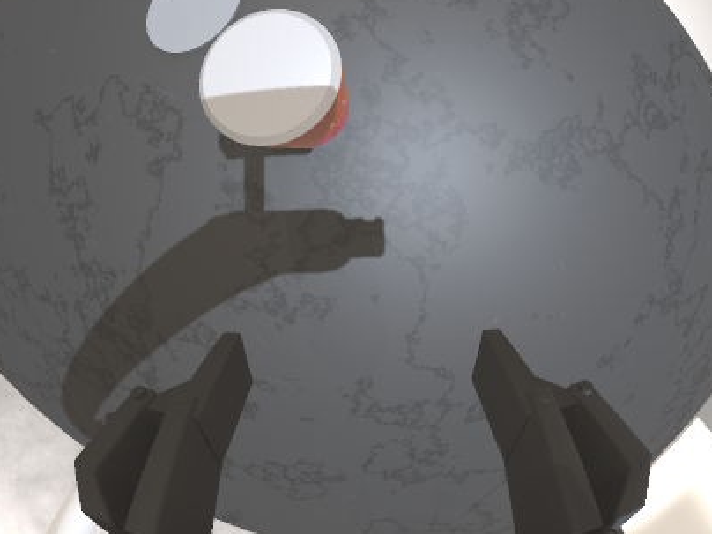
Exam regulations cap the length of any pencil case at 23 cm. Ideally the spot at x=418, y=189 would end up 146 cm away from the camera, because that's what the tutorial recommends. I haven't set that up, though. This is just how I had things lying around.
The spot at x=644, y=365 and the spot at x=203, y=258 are 60 cm apart.
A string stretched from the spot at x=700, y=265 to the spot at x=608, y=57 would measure 33 cm.
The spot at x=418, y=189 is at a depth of 25 cm.
